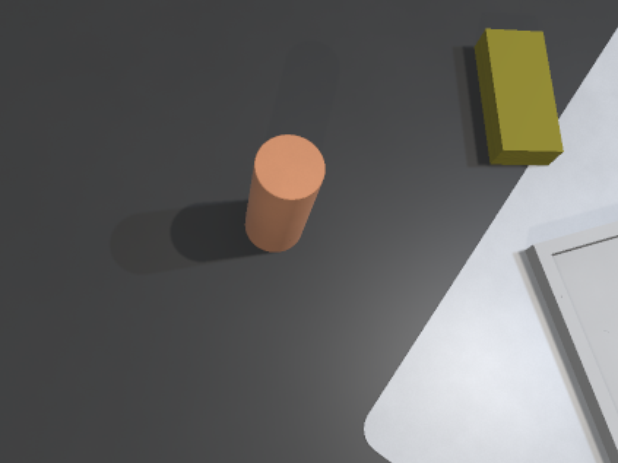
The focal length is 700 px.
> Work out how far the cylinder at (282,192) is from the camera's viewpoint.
Approximately 12 inches
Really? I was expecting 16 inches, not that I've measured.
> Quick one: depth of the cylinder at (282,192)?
Approximately 12 inches
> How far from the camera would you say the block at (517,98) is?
Approximately 16 inches
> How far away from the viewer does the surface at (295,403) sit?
Approximately 14 inches
